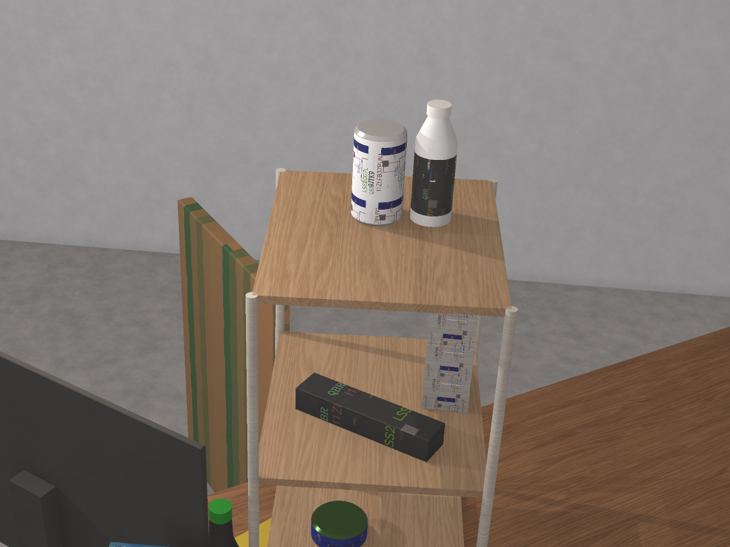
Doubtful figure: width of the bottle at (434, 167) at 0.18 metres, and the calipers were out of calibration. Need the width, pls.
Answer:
0.05 metres
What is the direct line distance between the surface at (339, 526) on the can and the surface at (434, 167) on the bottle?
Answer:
0.59 metres
